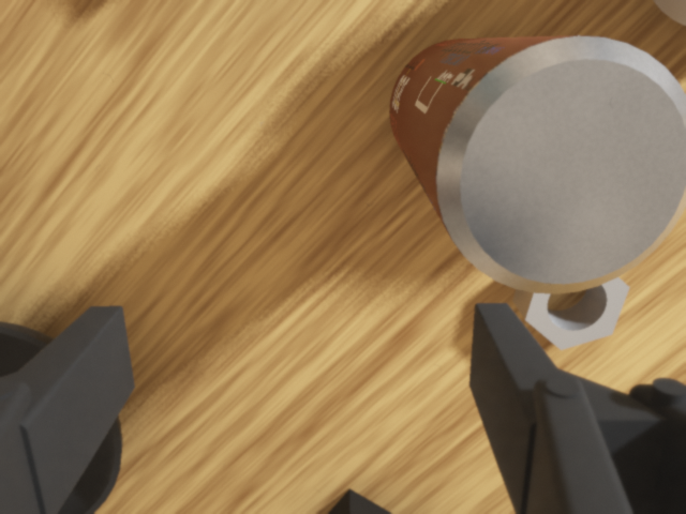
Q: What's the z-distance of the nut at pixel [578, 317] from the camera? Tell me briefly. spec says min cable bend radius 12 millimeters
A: 266 millimeters from the camera.
